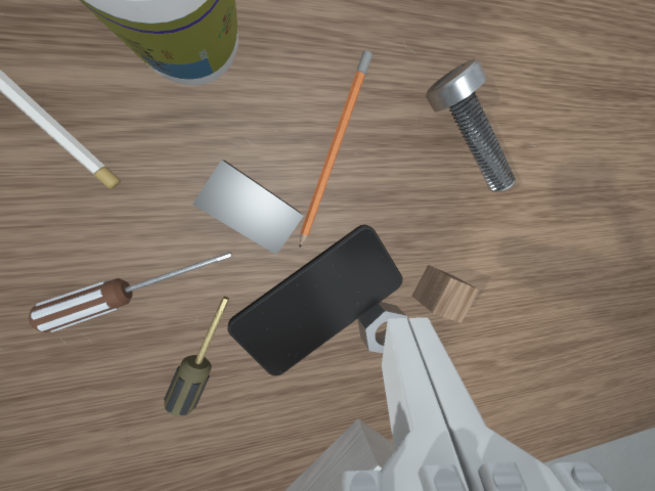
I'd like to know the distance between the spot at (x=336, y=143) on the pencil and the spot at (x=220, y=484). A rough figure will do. ~32 cm
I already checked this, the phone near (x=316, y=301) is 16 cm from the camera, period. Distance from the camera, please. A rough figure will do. 16 cm from the camera.
